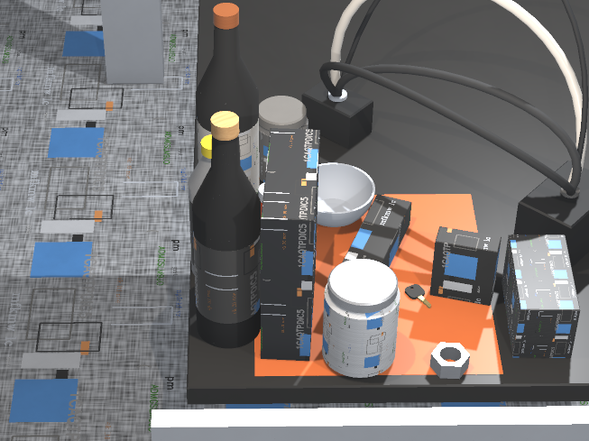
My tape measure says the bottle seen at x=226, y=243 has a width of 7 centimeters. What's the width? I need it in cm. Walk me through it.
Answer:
Physical size ~ 7.0 cm (given)
There's nothing to calculate: the width is 7.0 cm.
